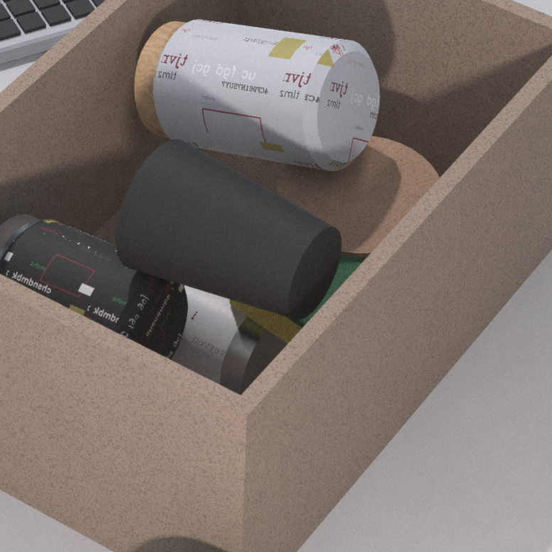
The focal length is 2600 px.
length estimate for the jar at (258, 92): 0.15 m
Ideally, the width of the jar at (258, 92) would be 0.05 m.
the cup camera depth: 1.43 m
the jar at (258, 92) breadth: 0.08 m
